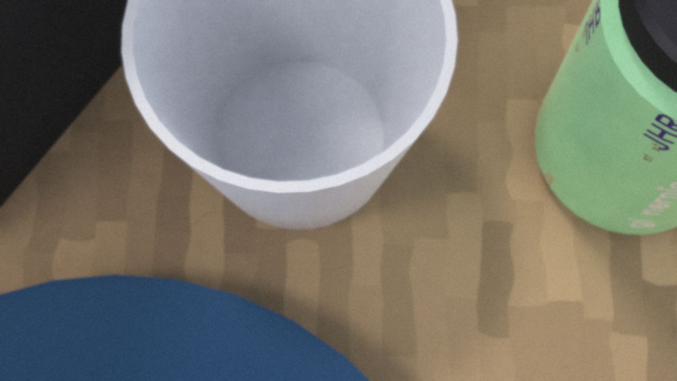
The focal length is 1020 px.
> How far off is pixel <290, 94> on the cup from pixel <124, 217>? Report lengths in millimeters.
As the crow flies, pixel <290, 94> on the cup to pixel <124, 217> is 71 mm.
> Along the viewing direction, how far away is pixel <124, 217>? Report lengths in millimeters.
The camera sees pixel <124, 217> at a depth of 347 mm.
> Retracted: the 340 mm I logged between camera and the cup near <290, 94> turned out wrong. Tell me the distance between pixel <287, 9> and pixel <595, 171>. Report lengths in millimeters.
A straight line from pixel <287, 9> to pixel <595, 171> would be 112 mm long.
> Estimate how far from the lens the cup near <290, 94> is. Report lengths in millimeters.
The cup near <290, 94> is at a depth of 356 mm.
